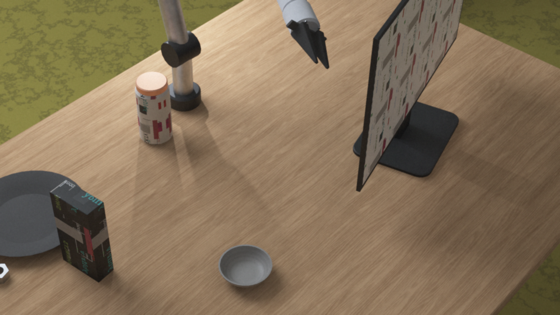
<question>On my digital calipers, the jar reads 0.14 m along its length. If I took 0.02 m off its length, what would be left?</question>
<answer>0.12 m.</answer>
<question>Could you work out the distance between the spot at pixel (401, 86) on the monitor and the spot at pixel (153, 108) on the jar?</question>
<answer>0.45 m.</answer>
